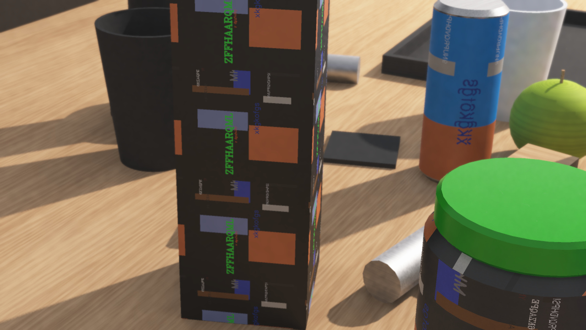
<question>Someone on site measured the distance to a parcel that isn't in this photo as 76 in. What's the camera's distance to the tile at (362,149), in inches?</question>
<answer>27.9</answer>
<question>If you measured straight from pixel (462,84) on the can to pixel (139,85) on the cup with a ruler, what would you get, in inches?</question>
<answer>9</answer>
